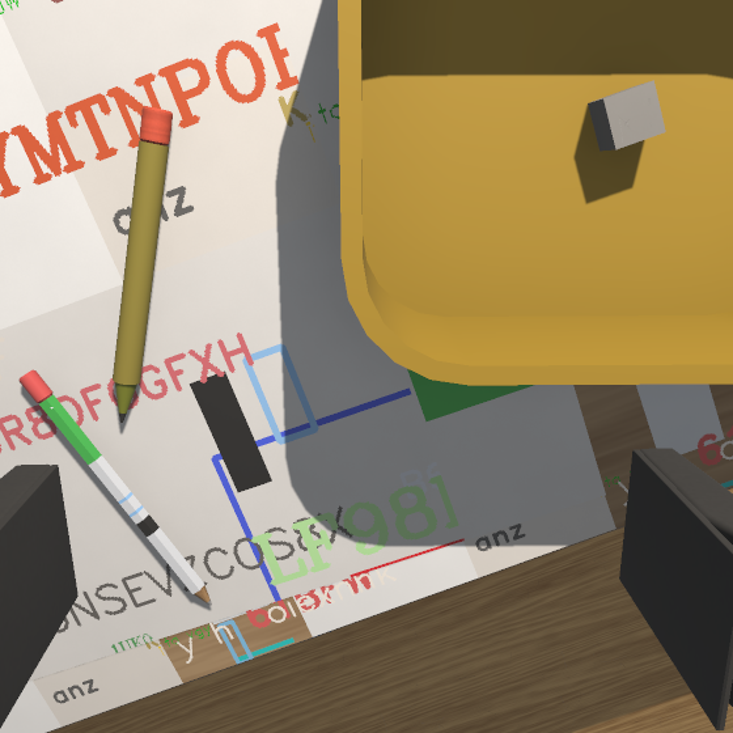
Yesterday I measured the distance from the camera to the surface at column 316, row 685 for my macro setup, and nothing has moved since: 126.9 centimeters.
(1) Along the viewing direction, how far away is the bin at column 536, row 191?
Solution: 27.9 centimeters
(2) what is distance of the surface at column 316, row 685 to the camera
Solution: 126.9 centimeters
